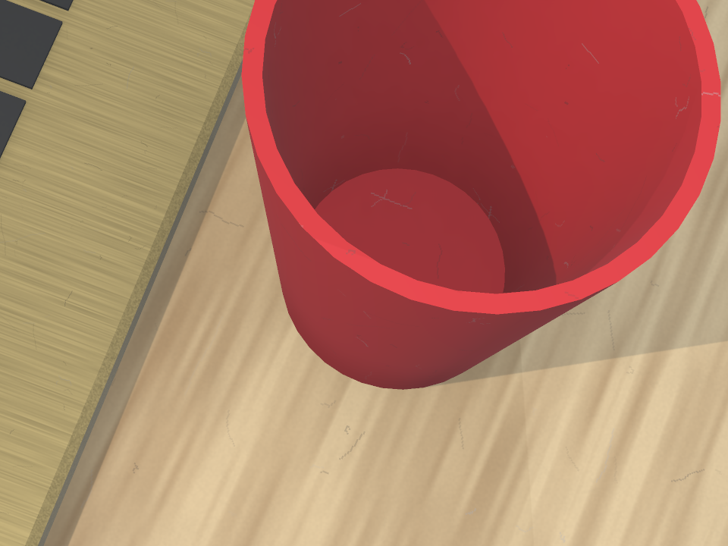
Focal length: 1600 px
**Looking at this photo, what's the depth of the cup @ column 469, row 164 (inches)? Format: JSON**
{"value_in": 13.1}

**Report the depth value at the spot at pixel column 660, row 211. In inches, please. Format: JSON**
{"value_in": 9.3}

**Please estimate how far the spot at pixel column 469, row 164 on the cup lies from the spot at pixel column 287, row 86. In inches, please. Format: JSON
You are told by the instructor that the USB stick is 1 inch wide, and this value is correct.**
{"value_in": 2.9}

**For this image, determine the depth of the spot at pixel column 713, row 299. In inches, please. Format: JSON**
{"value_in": 13.6}

